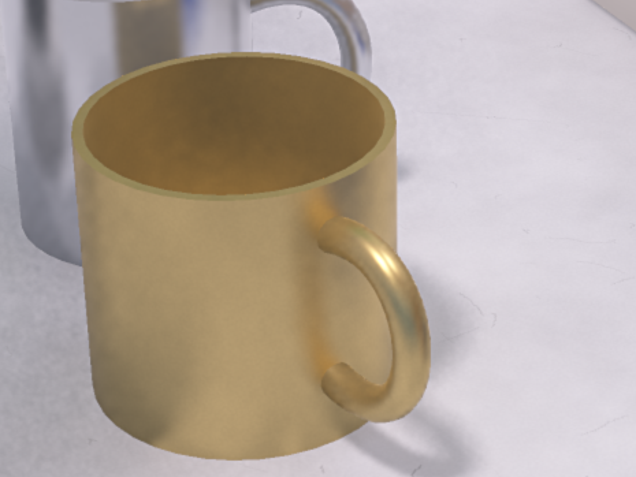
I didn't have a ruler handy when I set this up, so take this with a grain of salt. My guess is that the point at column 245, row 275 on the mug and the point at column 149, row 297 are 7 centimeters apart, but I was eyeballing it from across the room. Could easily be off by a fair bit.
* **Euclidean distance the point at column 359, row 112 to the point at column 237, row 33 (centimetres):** 7
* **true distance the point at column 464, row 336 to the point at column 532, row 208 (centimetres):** 8
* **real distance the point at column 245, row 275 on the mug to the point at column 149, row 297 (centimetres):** 3
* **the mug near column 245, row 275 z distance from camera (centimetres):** 59
